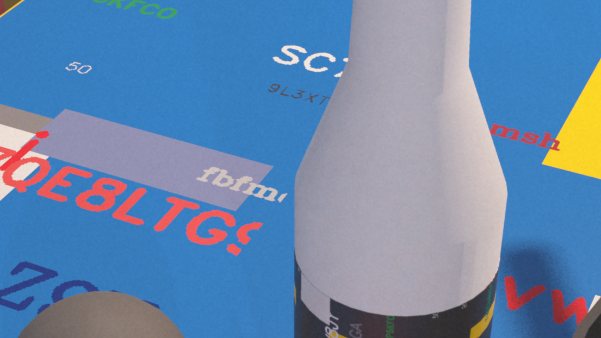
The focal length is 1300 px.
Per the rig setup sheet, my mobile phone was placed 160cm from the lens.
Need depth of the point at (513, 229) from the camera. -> Approx. 57cm
